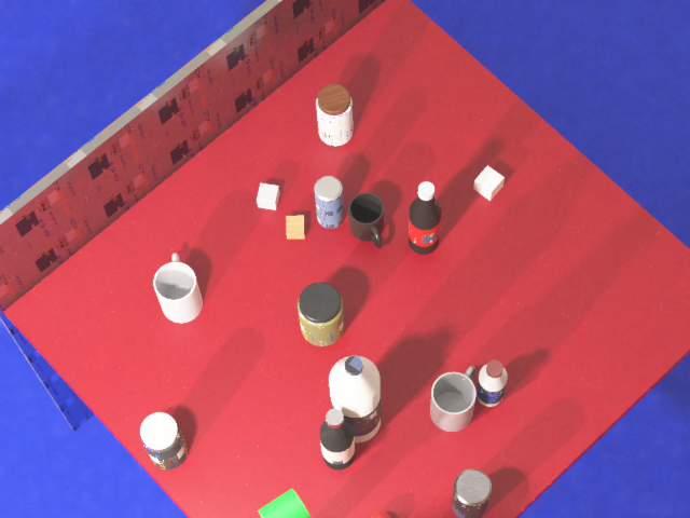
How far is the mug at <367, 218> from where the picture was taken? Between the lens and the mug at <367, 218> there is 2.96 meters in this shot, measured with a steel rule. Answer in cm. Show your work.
Depth ≈ 296.0 cm, as given
There's nothing to calculate: the depth is 296.0 cm.
